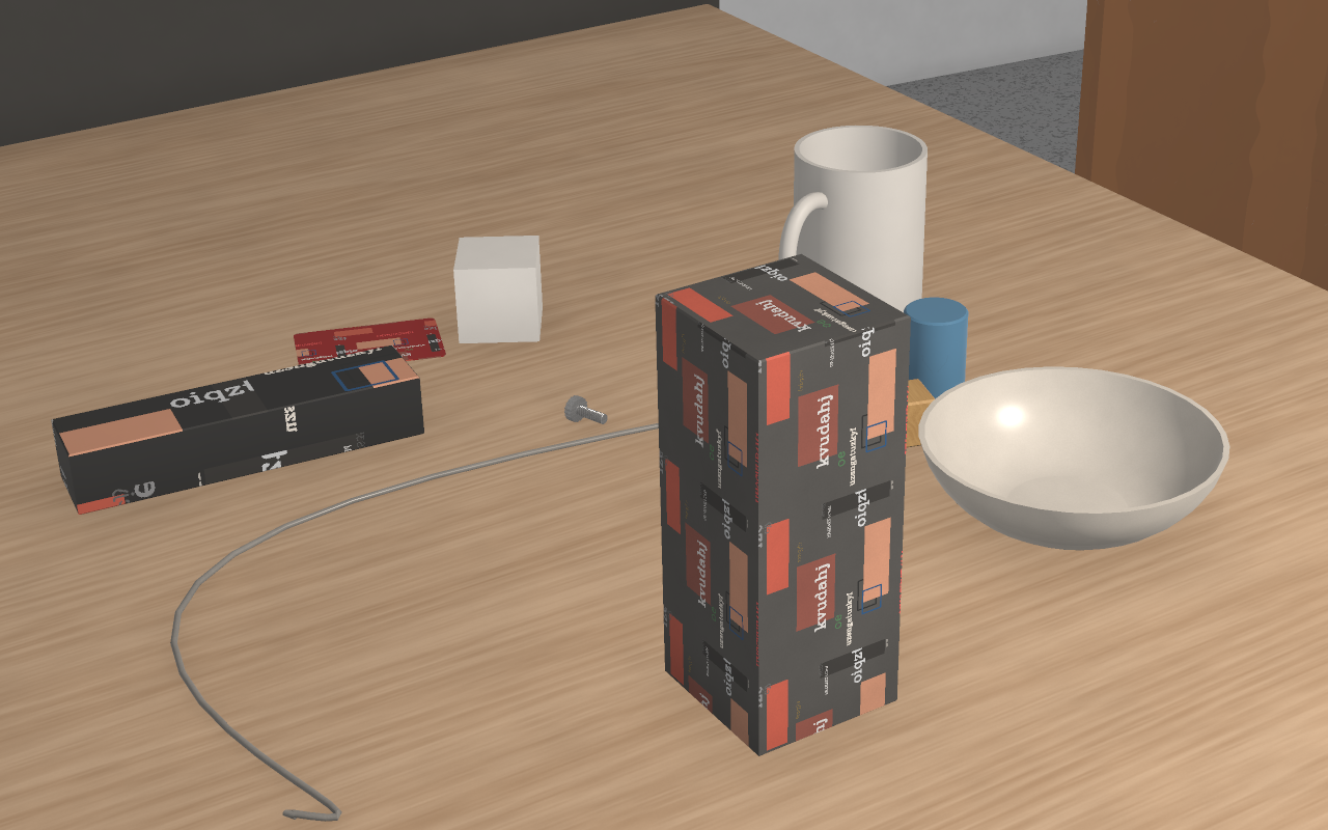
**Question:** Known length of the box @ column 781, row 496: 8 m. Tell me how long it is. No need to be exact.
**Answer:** 8 m can't be right. It looks like about 8 inches.

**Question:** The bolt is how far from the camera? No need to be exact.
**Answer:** 46 inches

